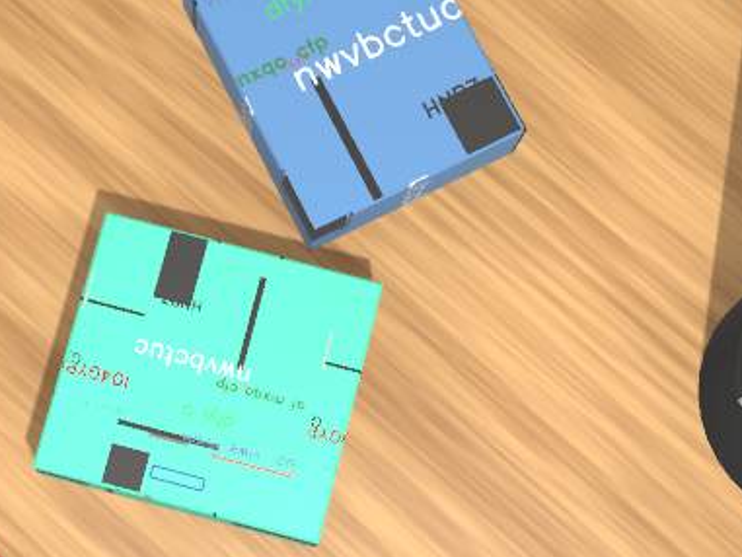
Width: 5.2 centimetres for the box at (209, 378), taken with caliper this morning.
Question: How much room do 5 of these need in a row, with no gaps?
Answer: 26 centimetres

